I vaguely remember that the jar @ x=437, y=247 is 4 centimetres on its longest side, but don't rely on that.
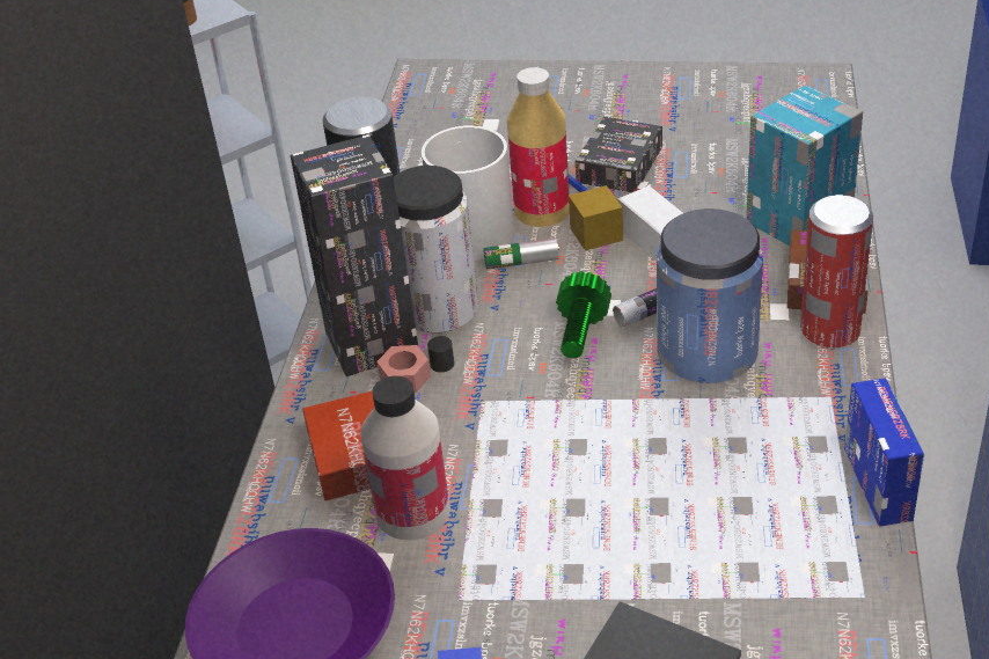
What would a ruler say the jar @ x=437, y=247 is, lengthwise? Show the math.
Depth ~ 122.8 cm
Edge pixels: (426, 166), (451, 331)
Size in pixels = sqrt((451 - 426)**2 + (331 - 166)**2) = 167 px
Focal length ~ 1390 px
Real size = depth * size in pixels / focal length = 122.8 * 167 / 1390 = 14.8 cm
